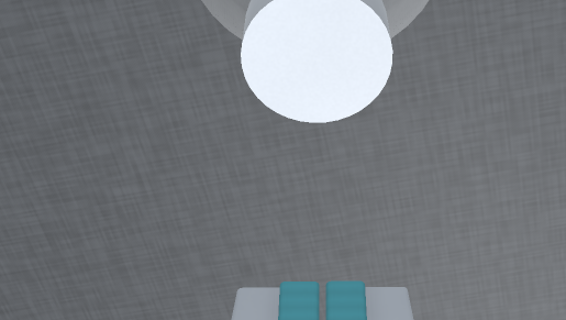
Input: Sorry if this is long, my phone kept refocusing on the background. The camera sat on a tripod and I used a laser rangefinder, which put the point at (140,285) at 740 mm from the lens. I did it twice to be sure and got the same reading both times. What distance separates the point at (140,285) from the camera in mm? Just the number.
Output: 740
